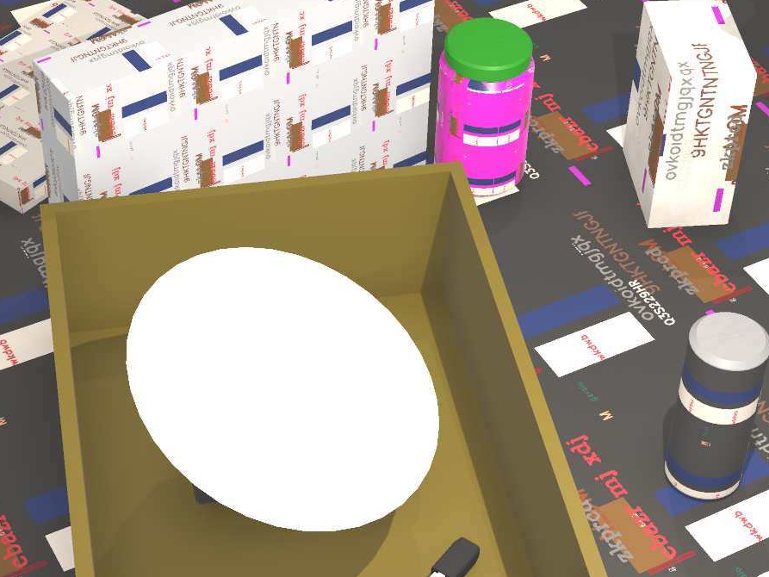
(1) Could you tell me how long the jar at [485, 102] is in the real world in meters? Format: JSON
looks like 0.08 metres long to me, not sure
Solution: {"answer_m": 0.14}
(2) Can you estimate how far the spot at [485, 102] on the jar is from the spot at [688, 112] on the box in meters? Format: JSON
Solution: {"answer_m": 0.15}
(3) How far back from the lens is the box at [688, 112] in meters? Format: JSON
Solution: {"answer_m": 1.44}
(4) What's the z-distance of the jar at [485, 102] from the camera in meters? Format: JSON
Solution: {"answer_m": 1.46}
